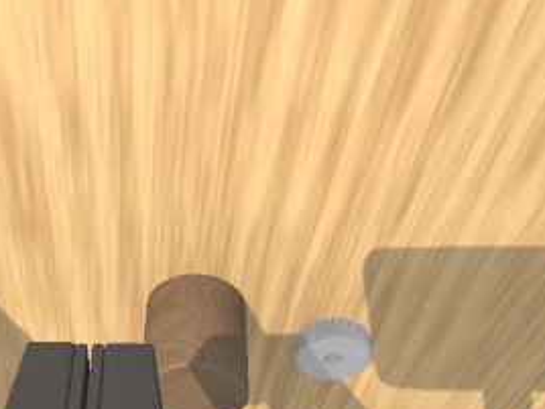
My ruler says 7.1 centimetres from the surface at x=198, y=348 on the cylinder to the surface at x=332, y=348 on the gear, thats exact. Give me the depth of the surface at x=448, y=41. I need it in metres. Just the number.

0.196

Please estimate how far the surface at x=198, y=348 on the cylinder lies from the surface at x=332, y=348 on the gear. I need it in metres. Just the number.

0.071

